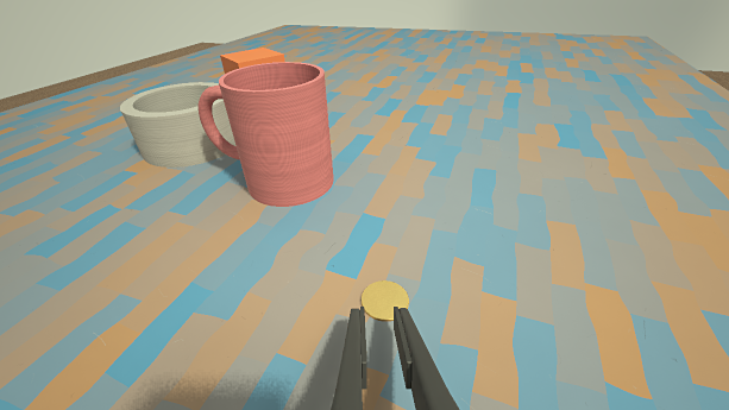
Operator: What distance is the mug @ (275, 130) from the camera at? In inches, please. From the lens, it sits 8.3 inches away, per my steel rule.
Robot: 8.3 inches
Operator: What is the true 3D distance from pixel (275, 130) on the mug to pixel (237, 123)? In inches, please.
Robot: 1.1 inches
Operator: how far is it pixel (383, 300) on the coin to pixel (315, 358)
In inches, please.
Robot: 1.8 inches
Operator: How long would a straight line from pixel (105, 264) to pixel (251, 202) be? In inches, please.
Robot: 3.8 inches
